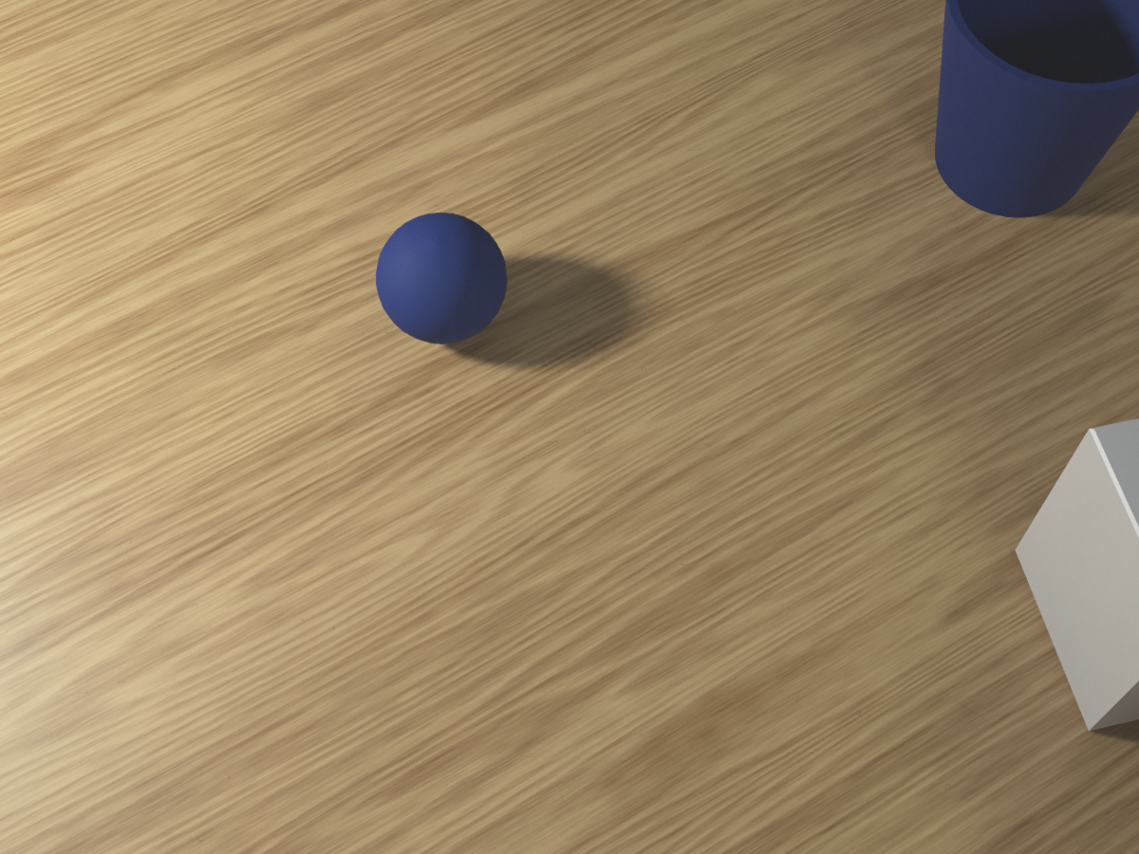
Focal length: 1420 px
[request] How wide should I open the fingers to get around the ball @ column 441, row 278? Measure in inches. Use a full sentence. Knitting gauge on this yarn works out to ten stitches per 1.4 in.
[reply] The span of the ball @ column 441, row 278 from edge to edge is 1.6 in.
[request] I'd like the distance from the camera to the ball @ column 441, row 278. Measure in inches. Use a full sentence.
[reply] The ball @ column 441, row 278 is at a depth of 17.5 in.
